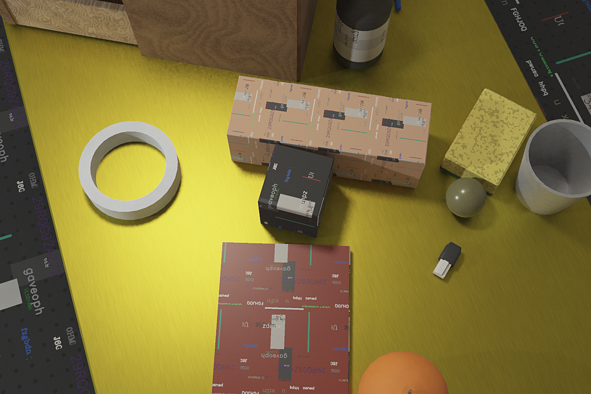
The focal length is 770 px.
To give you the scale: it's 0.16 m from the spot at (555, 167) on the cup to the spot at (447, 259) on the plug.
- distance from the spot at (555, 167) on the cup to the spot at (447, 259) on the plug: 0.16 m
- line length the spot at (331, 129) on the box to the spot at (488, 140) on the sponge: 0.167 m
